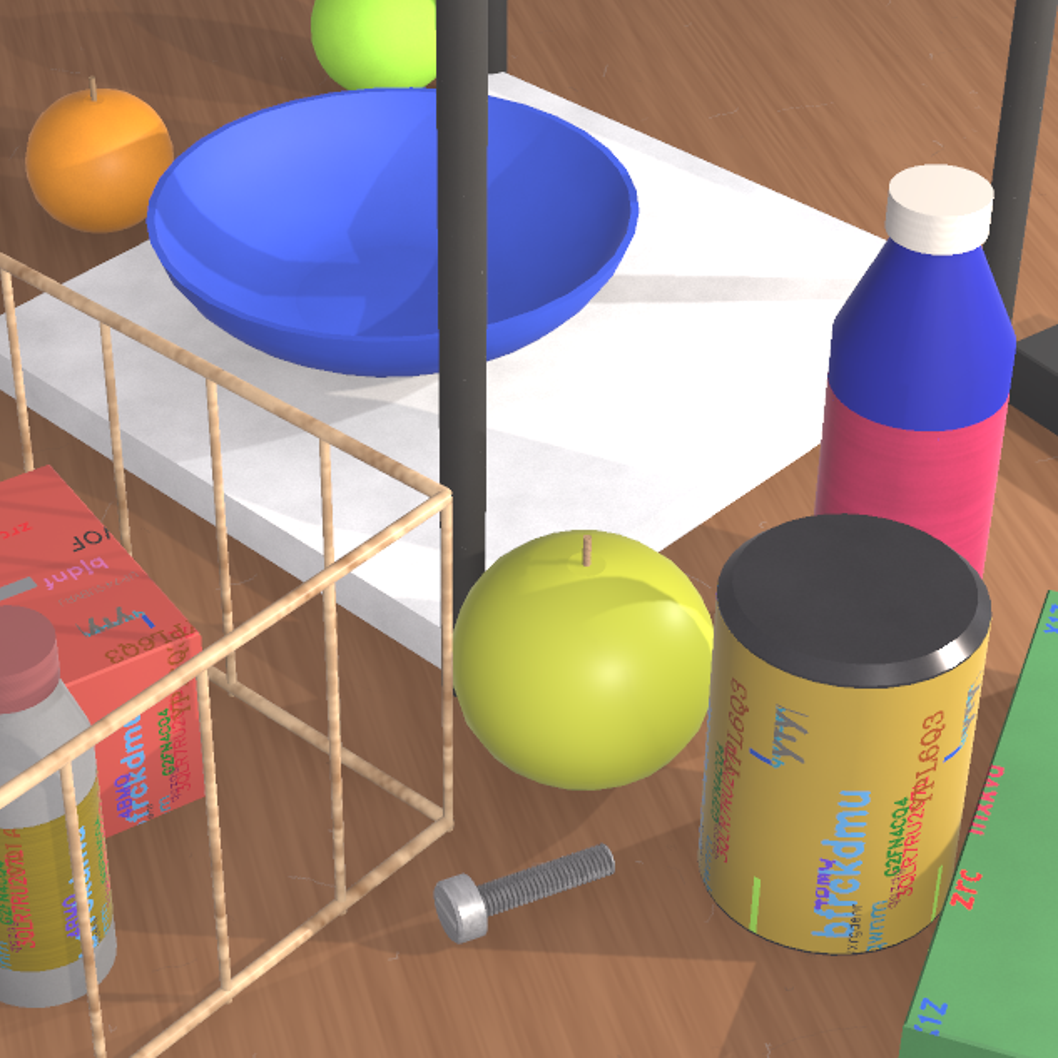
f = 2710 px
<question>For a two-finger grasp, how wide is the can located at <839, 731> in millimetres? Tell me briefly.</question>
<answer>72 millimetres</answer>
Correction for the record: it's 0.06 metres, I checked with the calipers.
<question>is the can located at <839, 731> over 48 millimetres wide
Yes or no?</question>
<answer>yes</answer>
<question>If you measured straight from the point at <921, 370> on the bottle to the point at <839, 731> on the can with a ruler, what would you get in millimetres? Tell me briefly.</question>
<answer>112 millimetres</answer>
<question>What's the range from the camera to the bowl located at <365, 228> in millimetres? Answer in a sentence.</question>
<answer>That's 891 millimetres.</answer>
